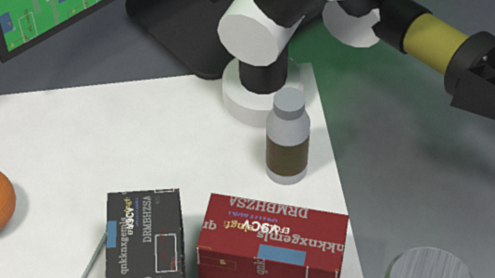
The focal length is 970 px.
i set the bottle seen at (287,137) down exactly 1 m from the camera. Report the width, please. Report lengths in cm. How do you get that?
Distance ≈ 100.0 cm (given)
Endpoints: (266, 135), (309, 136)
Size in pixels = √((309 − 266)² + (136 − 135)²) = 43 px
Physical size = distance × size in pixels / focal length = 100.0 × 43 / 970 = 4.4 cm
